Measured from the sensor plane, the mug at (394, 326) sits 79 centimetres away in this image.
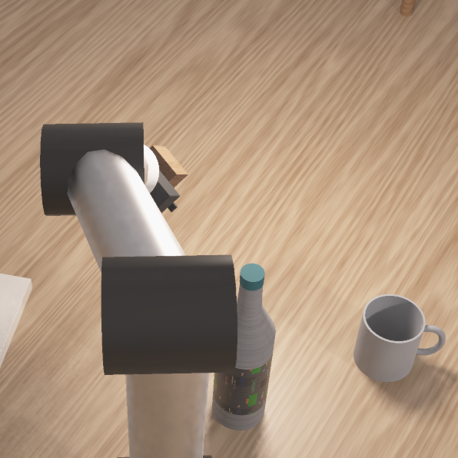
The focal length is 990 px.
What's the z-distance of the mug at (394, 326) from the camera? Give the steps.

Depth = 79.0 cm (as stated)
Answer: 79.0 cm
